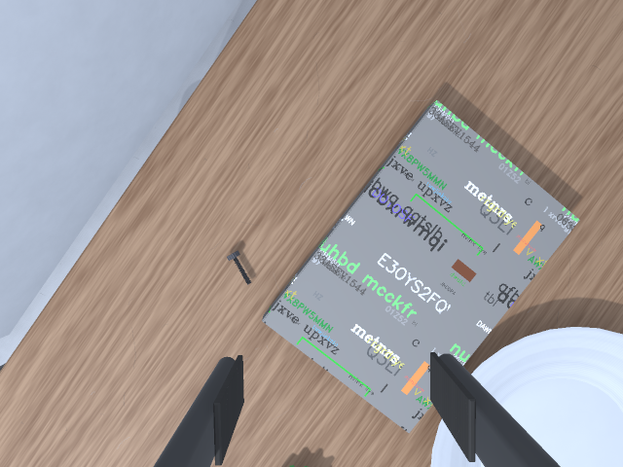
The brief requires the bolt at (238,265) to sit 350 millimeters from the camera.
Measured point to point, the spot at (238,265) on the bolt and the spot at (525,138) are 294 millimeters apart.
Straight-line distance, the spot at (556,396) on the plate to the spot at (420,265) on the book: 194 millimeters.
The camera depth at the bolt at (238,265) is 375 millimeters.
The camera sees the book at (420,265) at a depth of 369 millimeters.
